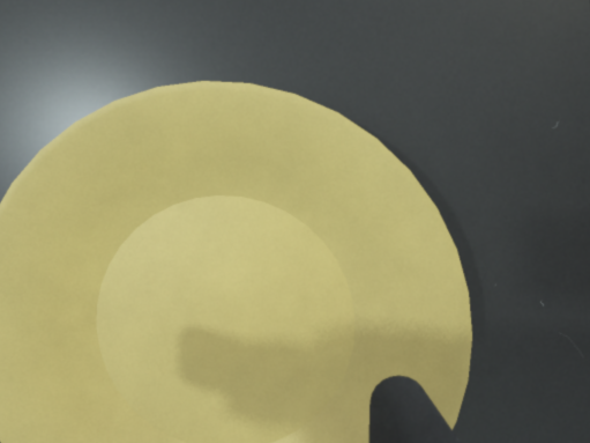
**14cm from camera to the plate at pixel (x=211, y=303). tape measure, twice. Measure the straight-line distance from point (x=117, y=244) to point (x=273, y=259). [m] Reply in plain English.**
I get 0.046m.

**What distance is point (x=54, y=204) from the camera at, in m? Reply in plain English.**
The depth is 0.13m.

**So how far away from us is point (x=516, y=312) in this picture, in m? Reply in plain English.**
It's 0.14m away.

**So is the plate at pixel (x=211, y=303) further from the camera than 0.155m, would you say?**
No.

